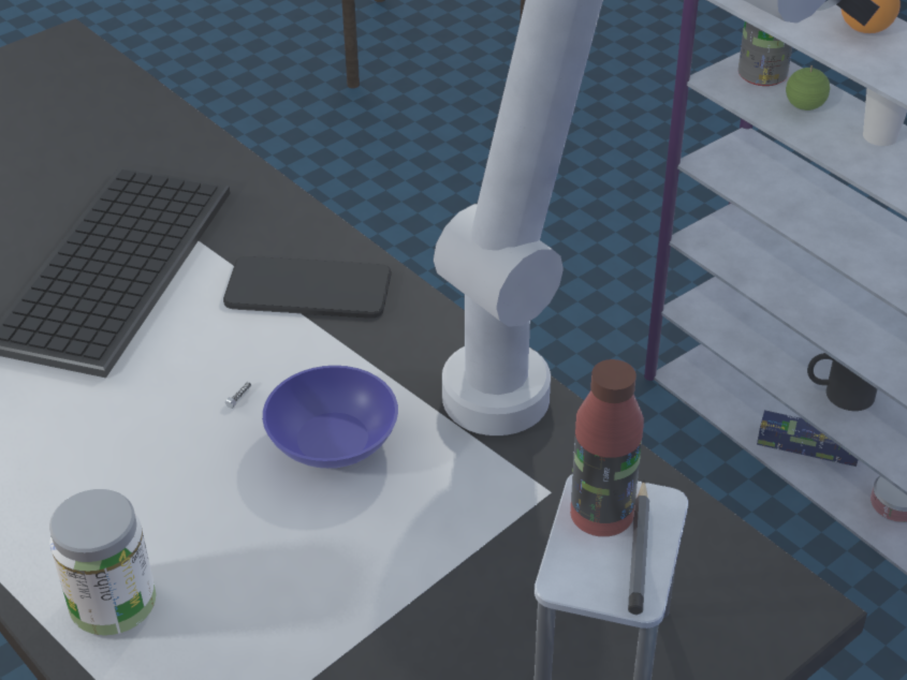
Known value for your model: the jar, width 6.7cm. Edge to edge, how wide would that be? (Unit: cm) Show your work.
Physical size ≈ 6.7 cm (as stated)
There's nothing to calculate: the width is 6.7 cm.
